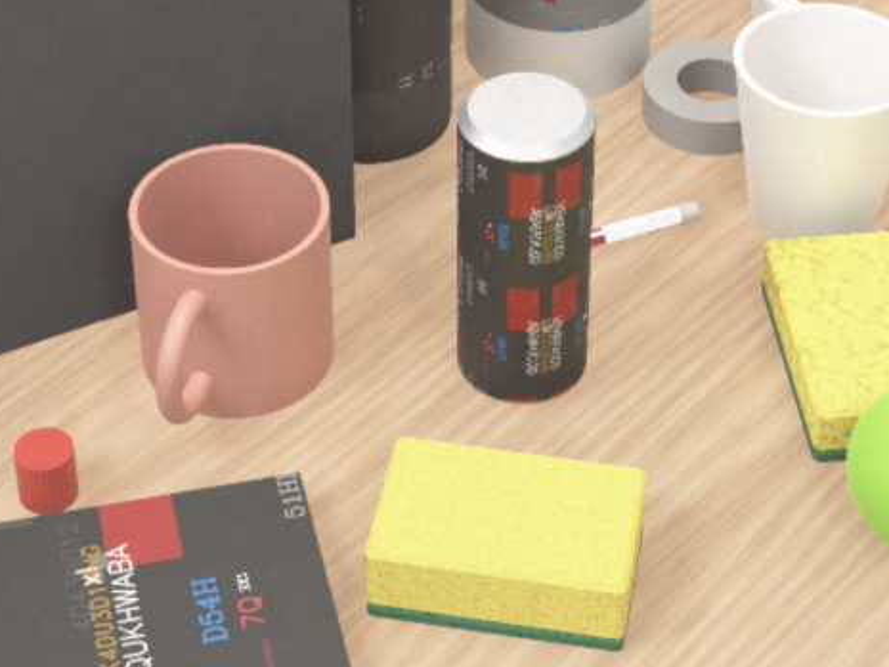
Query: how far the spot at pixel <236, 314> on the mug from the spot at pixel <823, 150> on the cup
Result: Roughly 25.5 cm
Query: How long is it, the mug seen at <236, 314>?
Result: Roughly 10.9 cm
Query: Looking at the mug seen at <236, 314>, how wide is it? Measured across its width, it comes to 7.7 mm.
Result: 7.7 mm can't be right. It looks like about 7.7 cm.
